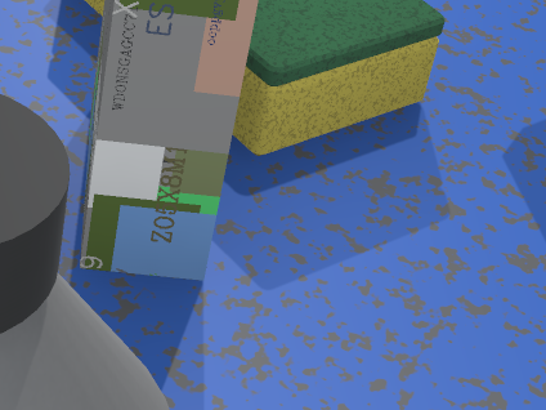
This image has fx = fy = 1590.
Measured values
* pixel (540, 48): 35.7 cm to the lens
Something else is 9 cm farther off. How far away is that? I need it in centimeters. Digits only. 44.7
